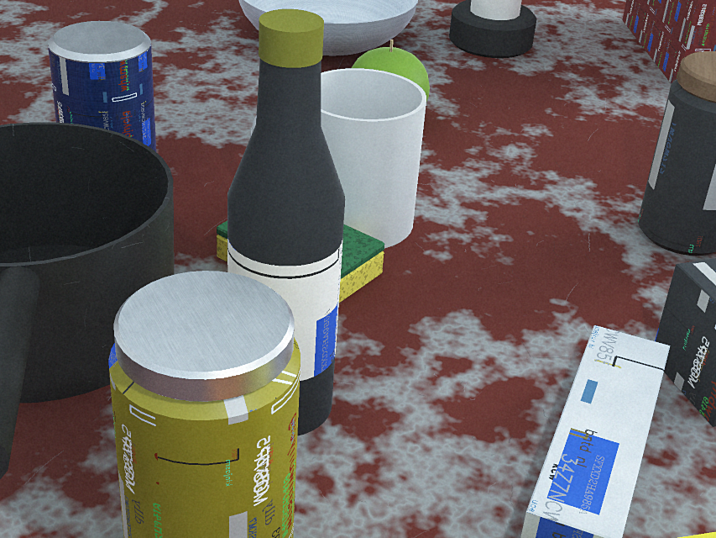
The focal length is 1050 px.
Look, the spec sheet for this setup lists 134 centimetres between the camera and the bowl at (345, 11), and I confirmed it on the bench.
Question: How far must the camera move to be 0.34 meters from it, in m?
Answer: 1 meter.

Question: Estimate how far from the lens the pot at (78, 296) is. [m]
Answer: 0.674 meters.

